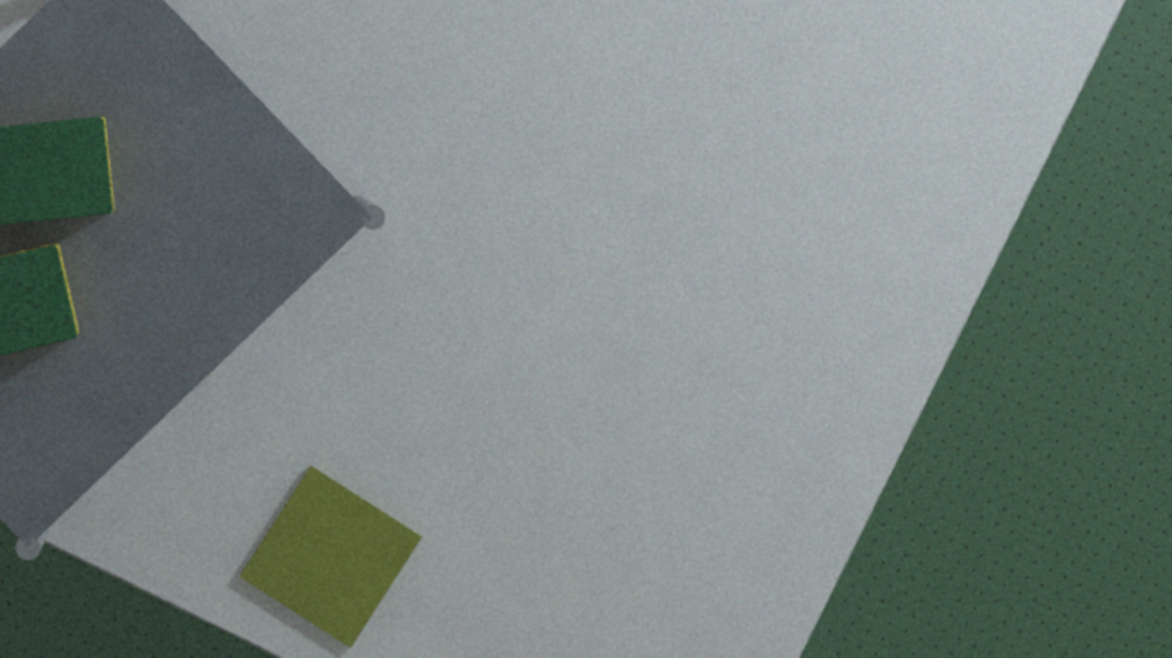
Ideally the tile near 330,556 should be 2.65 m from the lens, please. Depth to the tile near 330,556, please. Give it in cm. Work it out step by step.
Actual size ≈ 10.5 cm
Opposite edges: (274, 520), (387, 592)
Apparent size = √((387 - 274)² + (592 - 520)²) = 134 px
Focal length ≈ 3360 px
Depth = focal length × actual size / apparent size = 3360 × 10.5 / 134 = 263.3 cm
